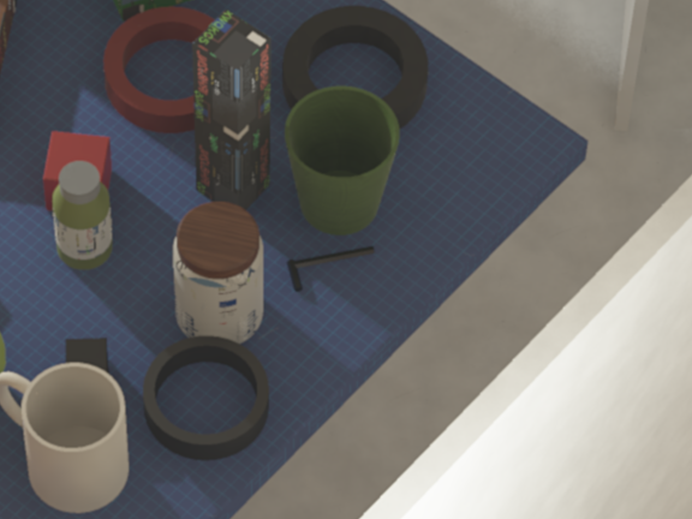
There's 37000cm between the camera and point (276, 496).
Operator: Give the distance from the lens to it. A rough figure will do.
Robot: About 347cm, going by the photo. Is 37000cm a typo?
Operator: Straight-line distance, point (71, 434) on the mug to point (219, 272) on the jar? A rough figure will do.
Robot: 17cm
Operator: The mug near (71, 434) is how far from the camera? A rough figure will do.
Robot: 253cm
